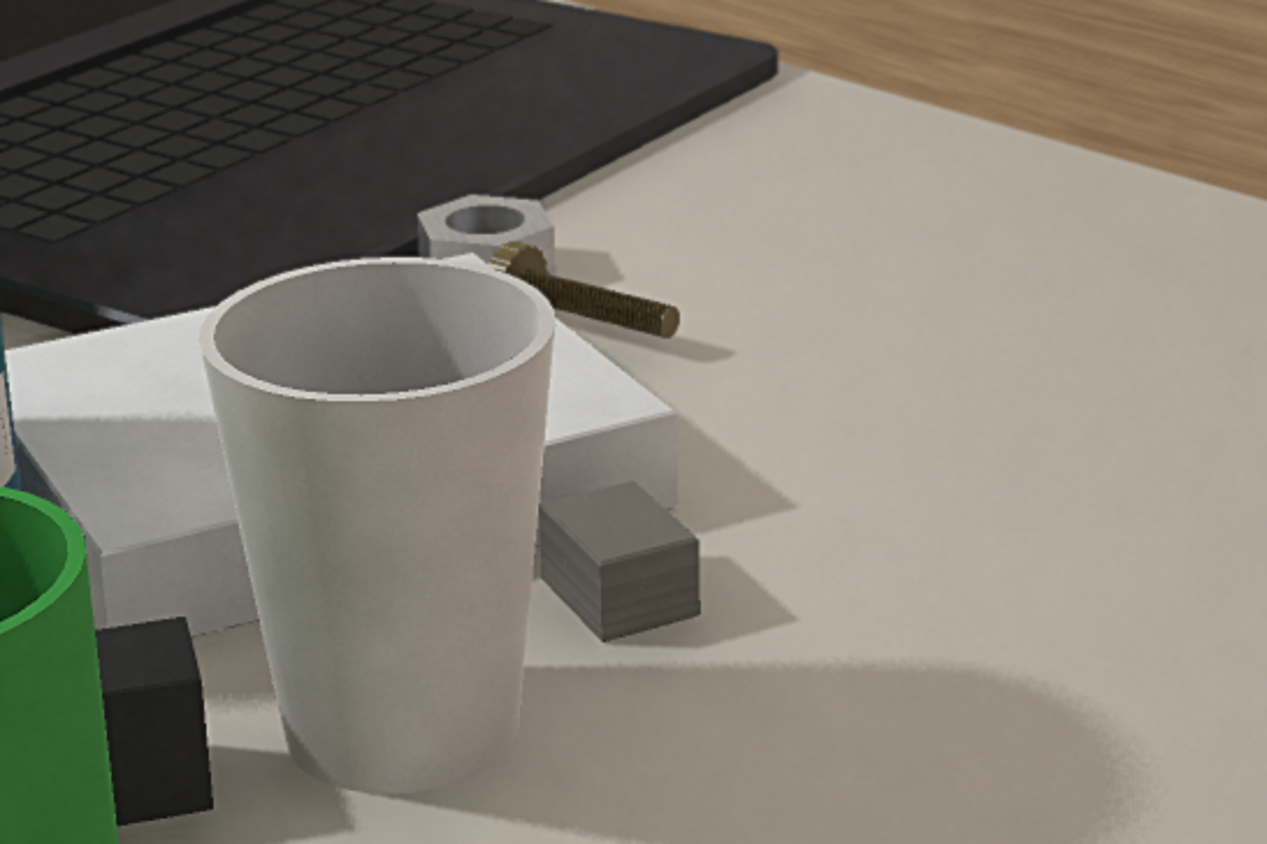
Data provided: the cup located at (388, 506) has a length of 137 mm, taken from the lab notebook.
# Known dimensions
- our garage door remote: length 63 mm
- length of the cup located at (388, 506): 137 mm.
